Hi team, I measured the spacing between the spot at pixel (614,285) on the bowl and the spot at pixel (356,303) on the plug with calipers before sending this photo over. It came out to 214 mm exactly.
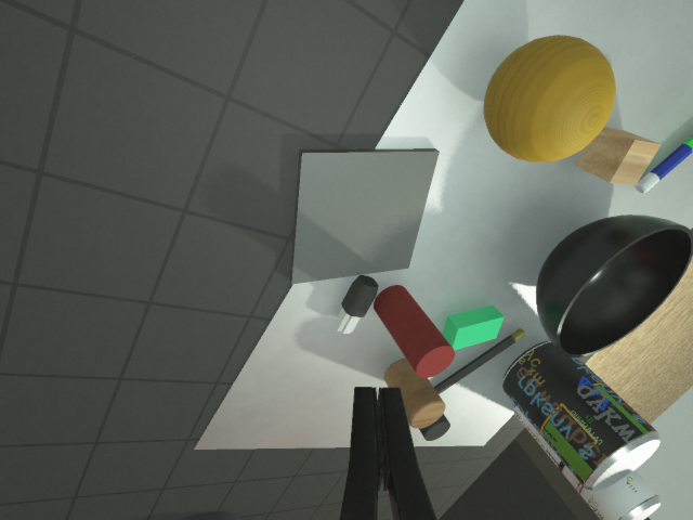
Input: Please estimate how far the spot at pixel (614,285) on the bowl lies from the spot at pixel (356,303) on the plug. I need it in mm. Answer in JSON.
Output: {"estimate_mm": 214}
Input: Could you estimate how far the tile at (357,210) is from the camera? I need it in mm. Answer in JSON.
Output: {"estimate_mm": 203}
